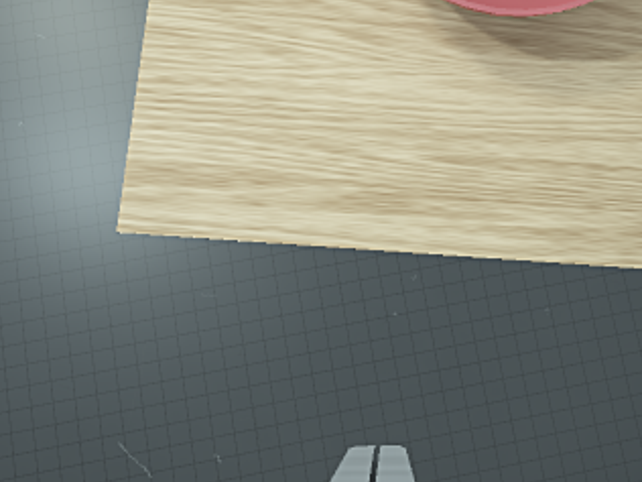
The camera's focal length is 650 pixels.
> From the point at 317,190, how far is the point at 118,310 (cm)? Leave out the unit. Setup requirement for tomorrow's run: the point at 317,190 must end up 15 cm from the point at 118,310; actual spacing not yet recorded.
12
